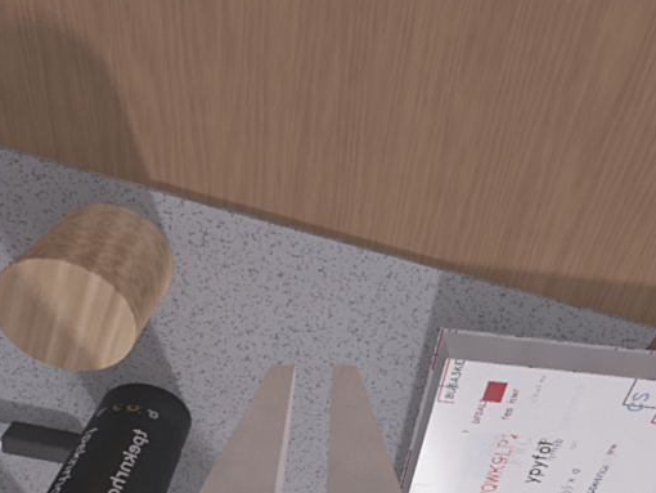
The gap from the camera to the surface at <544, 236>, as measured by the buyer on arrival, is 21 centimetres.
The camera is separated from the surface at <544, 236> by 21 centimetres.
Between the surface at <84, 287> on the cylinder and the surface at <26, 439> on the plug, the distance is 14.5 centimetres.
